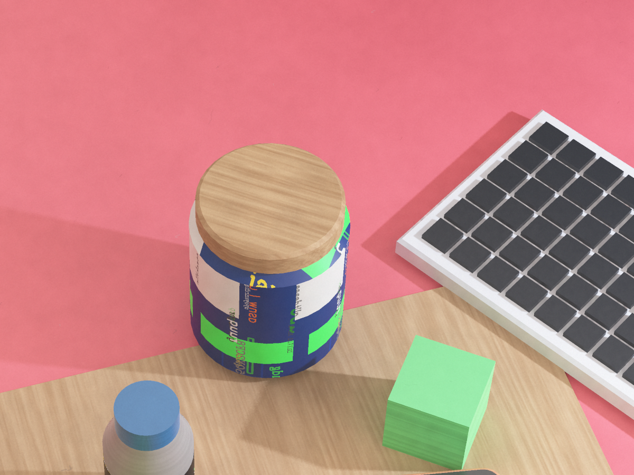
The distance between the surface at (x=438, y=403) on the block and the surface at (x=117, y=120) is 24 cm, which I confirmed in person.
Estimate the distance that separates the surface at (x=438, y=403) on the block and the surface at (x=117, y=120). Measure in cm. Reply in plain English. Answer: I'll go with the given 24 cm.
